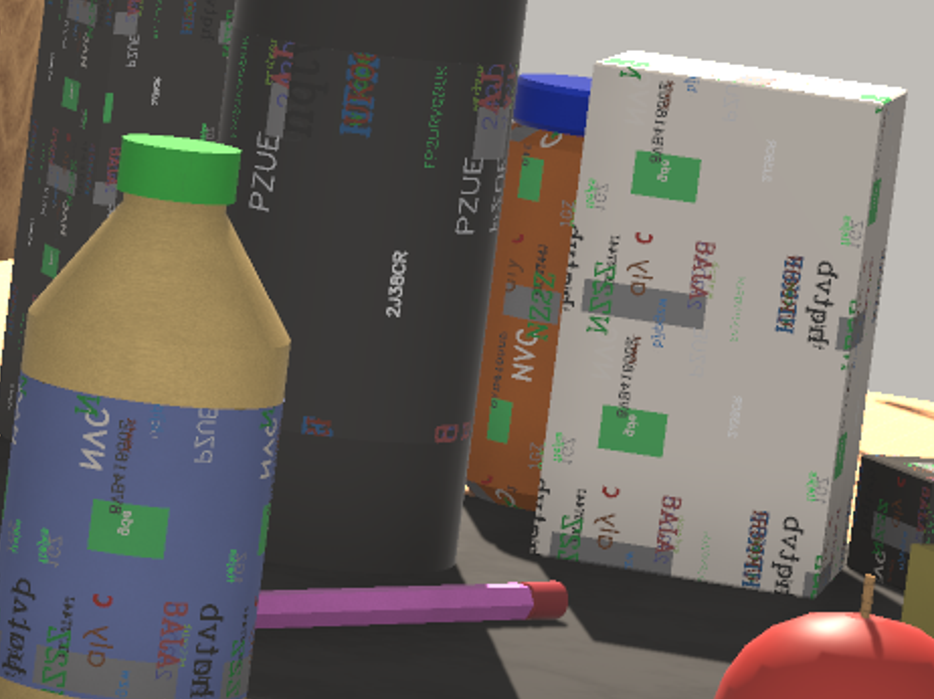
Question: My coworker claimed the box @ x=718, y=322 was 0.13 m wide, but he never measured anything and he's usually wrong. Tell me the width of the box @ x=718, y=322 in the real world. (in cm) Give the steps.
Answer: Depth ≈ 188.0 cm
Opposite edges: (562, 303), (872, 344)
Apparent size = √((872 − 562)² + (344 − 303)²) = 313 px
Focal length ≈ 6080 px
True size = depth × apparent size ÷ focal length = 188.0 × 313 ÷ 6080 = 9.7 cm
